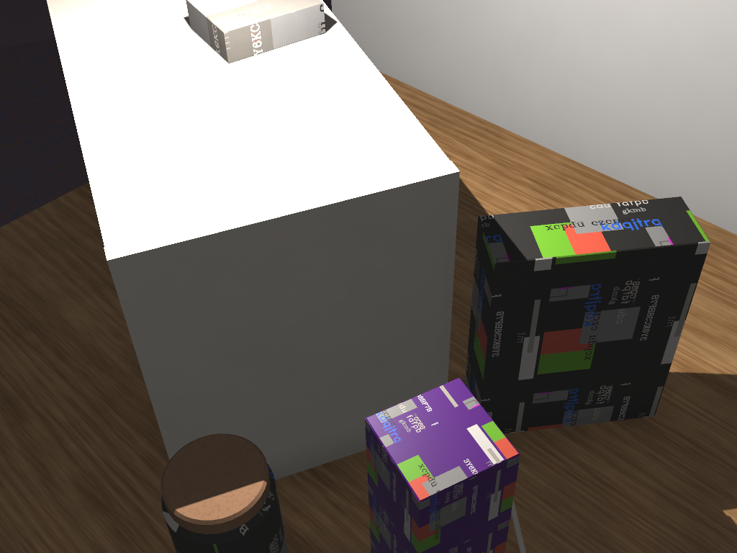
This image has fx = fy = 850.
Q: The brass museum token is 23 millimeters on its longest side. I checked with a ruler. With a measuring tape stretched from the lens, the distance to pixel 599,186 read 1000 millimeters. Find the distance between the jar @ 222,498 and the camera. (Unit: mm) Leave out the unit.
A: 536
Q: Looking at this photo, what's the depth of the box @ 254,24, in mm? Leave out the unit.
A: 676
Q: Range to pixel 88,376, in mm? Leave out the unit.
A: 804
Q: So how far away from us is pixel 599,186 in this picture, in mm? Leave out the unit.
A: 1000
